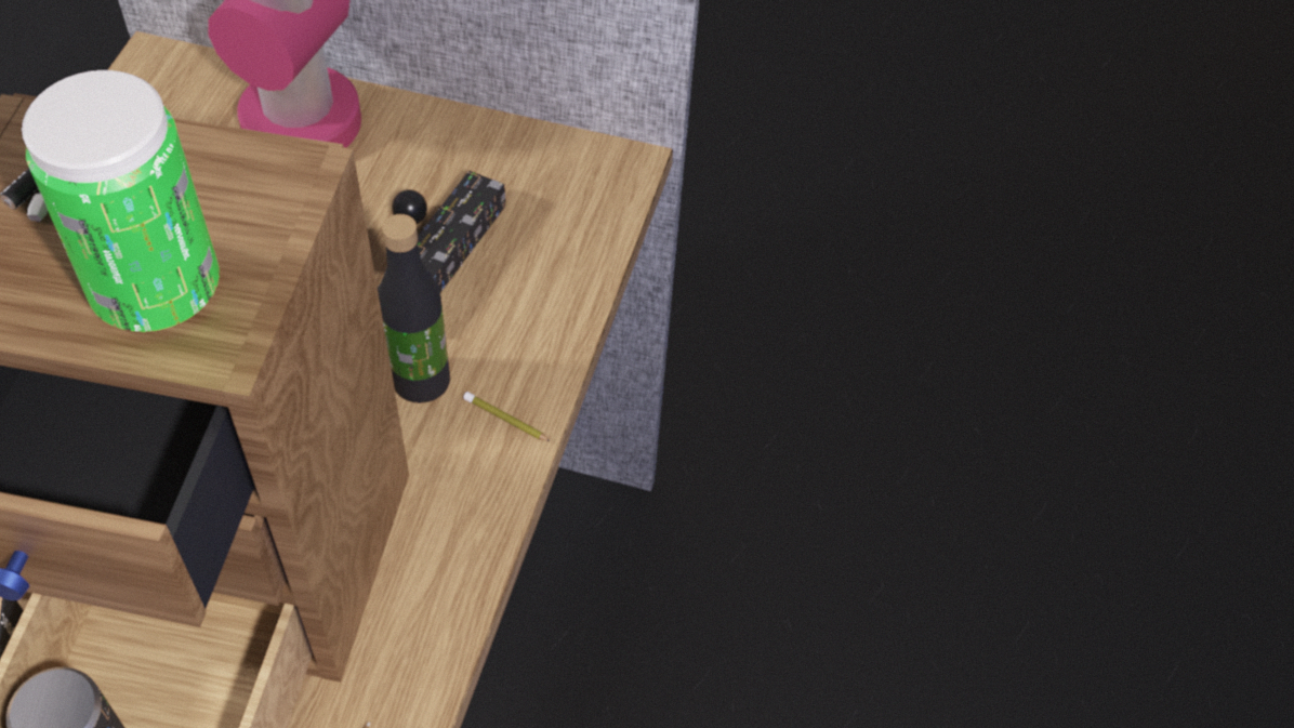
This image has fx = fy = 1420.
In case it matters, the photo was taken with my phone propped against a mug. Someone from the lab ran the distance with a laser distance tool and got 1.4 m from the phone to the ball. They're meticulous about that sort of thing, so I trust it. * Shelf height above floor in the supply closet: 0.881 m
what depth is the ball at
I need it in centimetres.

140 centimetres

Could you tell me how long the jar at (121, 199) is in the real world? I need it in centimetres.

15 centimetres

